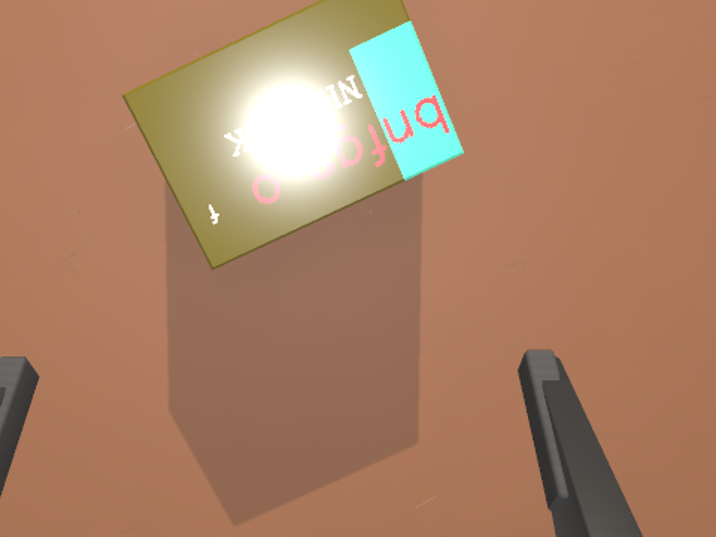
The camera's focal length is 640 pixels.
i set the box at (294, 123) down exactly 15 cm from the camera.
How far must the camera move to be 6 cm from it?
9 cm
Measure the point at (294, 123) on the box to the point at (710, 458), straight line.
~19.7 cm
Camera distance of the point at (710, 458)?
~23.8 cm
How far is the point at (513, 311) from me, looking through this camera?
~21.9 cm
